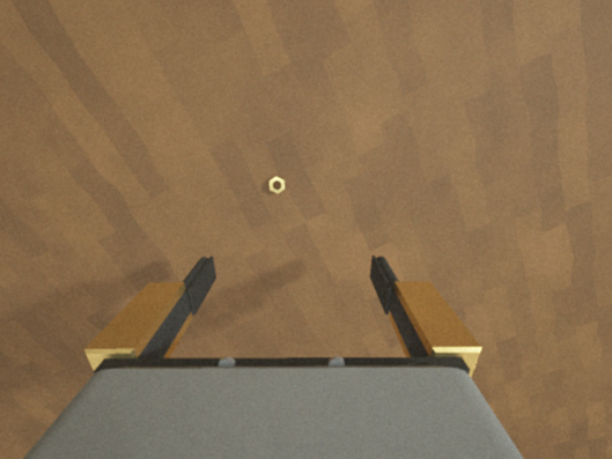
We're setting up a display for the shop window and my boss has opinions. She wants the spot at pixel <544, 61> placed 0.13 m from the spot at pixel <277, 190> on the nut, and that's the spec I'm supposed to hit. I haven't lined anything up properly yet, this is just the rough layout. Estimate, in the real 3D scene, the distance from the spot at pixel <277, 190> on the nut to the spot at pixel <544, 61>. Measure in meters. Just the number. 0.178
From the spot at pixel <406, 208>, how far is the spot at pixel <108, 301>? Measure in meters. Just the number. 0.24
